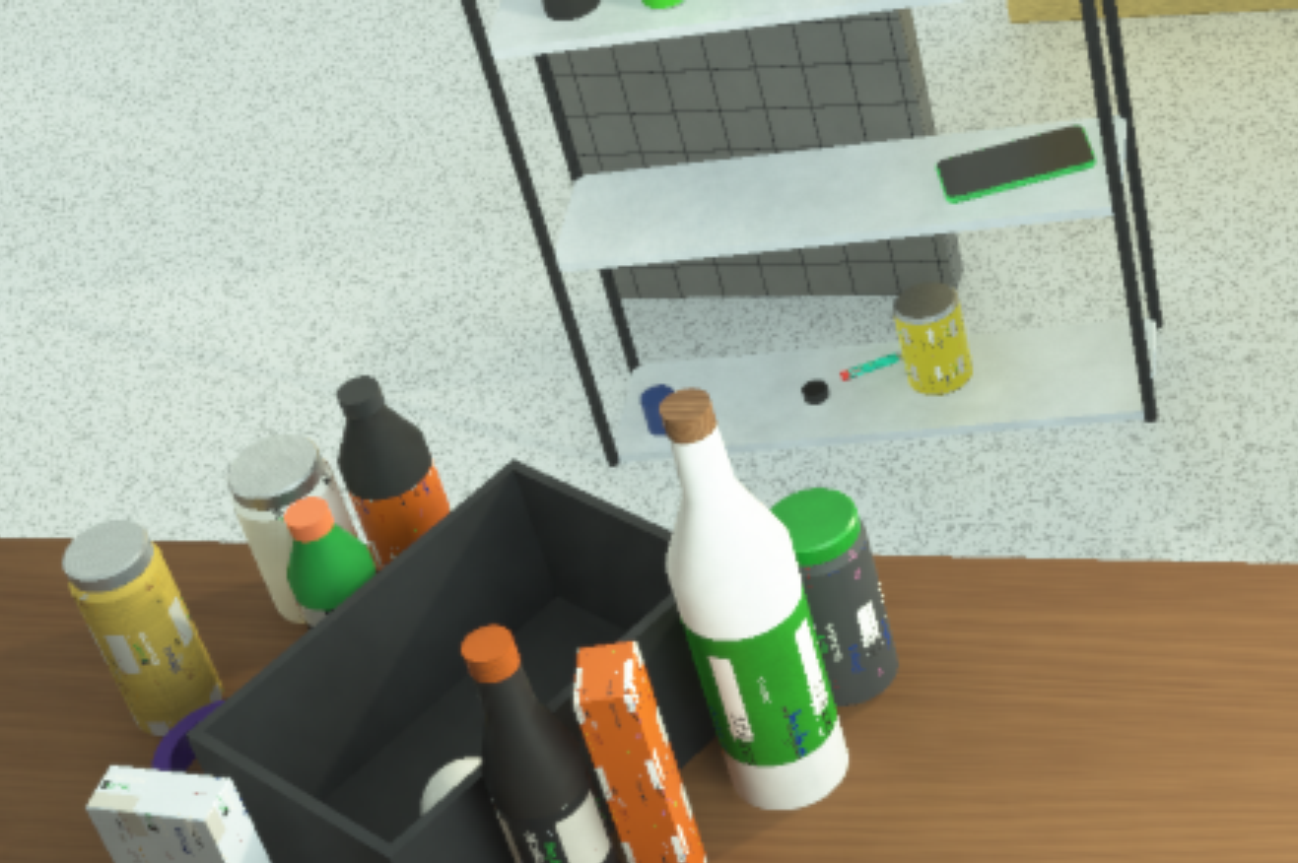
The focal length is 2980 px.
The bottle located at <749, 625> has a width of 0.07 m.
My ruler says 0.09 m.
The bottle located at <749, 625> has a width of 0.09 m.
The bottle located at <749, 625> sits 2.15 m from the camera.
